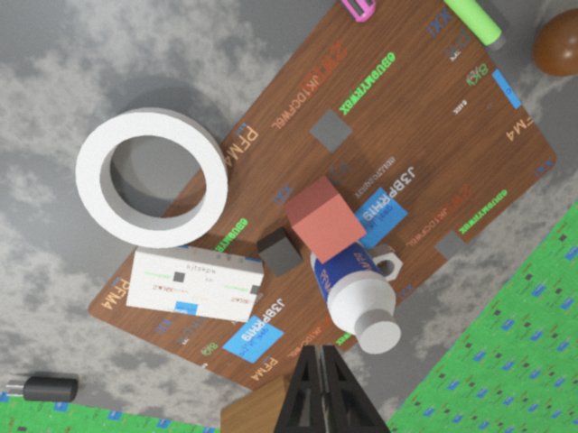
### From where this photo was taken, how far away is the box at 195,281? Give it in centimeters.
29.5 centimeters

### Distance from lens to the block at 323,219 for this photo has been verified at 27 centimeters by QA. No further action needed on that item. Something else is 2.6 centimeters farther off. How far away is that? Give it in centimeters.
29.6 centimeters

